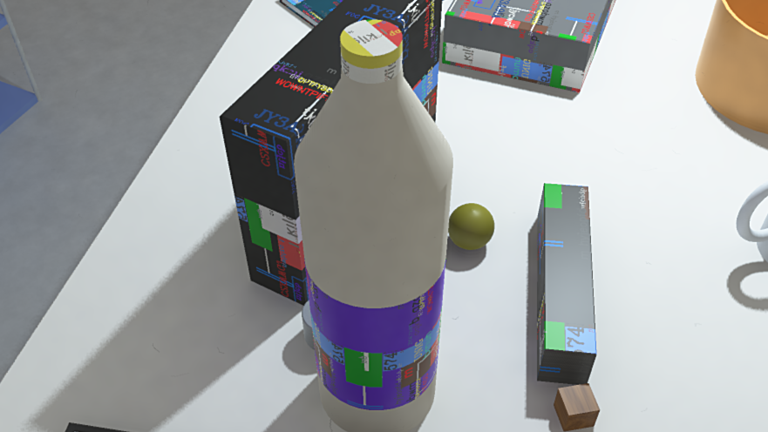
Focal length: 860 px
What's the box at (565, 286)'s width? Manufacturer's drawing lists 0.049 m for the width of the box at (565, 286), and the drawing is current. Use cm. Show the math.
True span = 4.9 cm (as stated)
There's nothing to calculate: the width is 4.9 cm.
